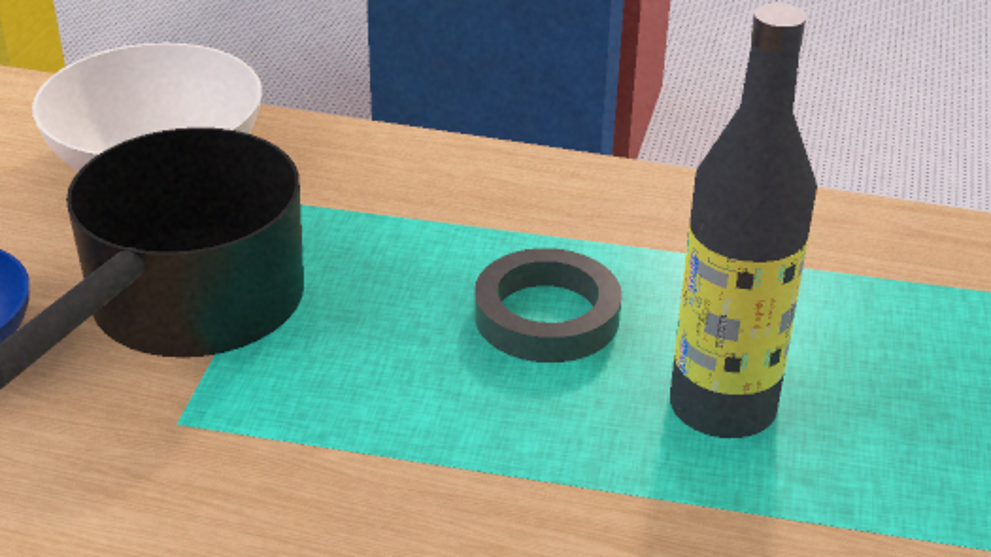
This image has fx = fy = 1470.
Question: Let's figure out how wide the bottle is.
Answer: 0.072m.

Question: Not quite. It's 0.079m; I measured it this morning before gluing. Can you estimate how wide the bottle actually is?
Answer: 0.079m.

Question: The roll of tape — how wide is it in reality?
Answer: 0.118m.

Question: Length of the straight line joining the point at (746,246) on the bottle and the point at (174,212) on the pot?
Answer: 0.542m.

